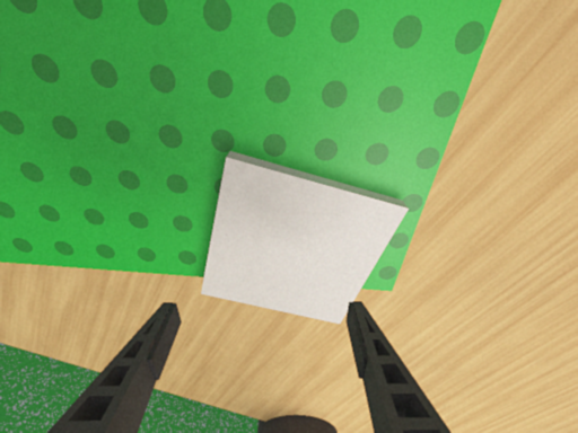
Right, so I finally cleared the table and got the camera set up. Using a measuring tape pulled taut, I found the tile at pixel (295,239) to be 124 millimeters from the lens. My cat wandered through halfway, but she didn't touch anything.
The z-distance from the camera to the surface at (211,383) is 204 millimeters.
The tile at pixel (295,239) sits 124 millimeters from the camera.
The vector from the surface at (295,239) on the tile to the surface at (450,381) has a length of 167 millimeters.
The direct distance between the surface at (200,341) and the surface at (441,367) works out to 158 millimeters.
